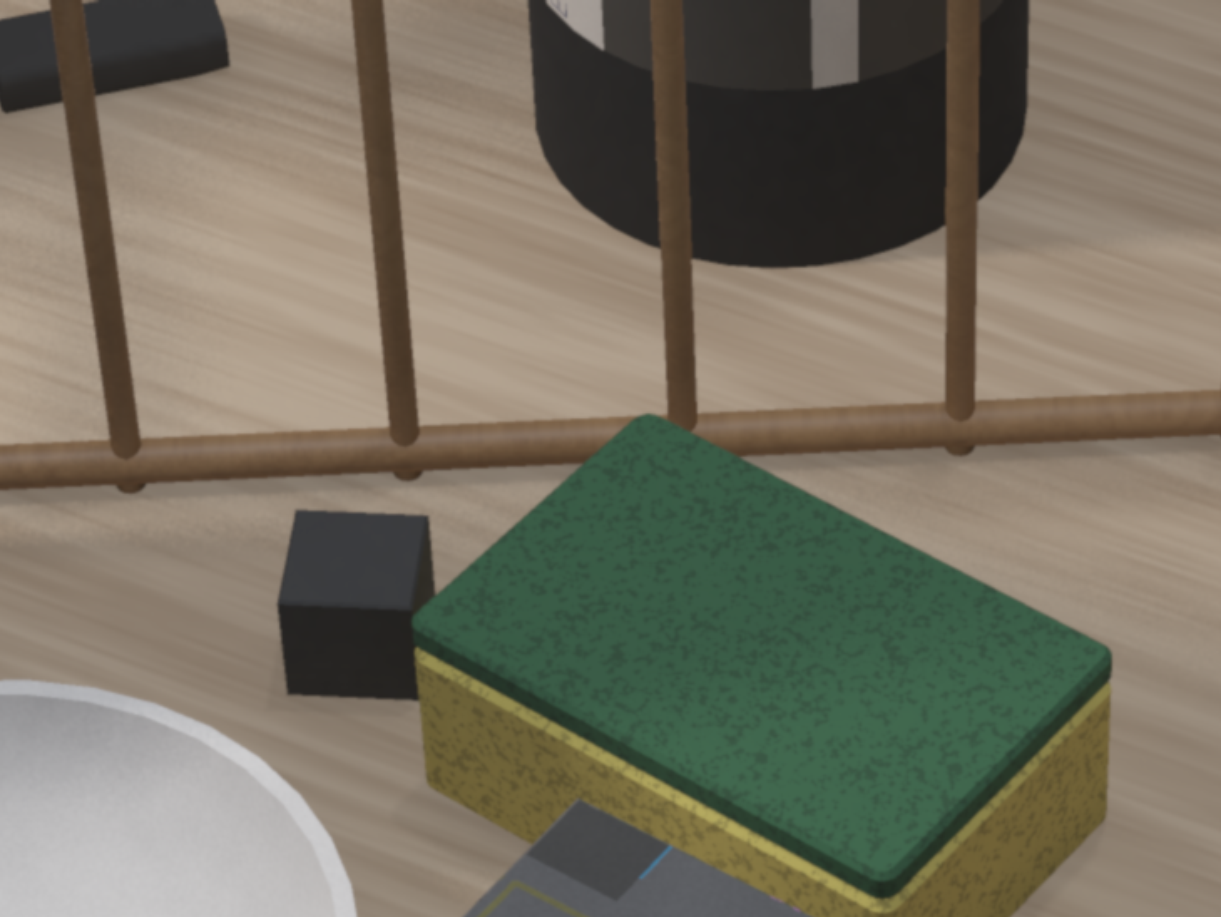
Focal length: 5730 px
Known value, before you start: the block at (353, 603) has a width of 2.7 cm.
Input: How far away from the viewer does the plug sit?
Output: 121.9 cm.
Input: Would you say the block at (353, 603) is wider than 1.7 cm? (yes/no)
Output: Yes.
